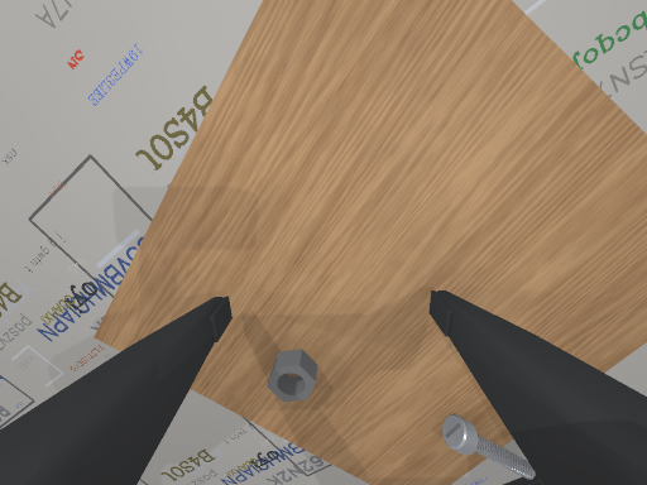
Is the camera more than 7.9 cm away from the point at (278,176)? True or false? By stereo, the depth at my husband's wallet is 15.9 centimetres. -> true
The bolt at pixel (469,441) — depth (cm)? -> ~15.1 cm
